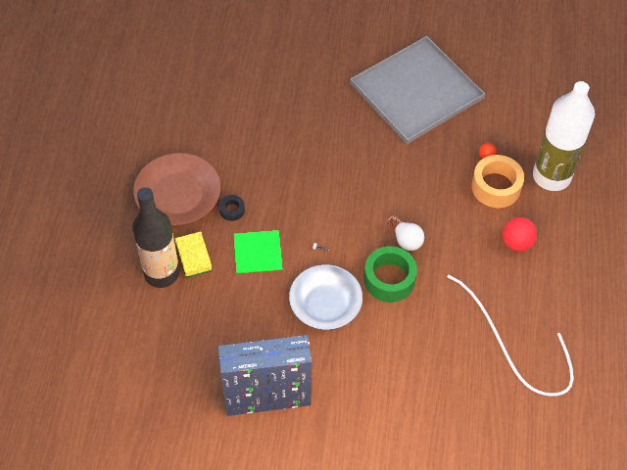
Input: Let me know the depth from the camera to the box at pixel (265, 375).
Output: 208 cm.
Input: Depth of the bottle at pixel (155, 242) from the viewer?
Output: 221 cm.
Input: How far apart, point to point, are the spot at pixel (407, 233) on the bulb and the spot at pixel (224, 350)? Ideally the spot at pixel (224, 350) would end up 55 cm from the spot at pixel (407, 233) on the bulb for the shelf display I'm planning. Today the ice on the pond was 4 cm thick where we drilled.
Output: 52 cm.
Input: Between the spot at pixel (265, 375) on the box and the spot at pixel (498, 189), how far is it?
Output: 71 cm.
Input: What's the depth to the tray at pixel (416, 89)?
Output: 265 cm.
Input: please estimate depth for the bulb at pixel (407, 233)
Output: 238 cm.
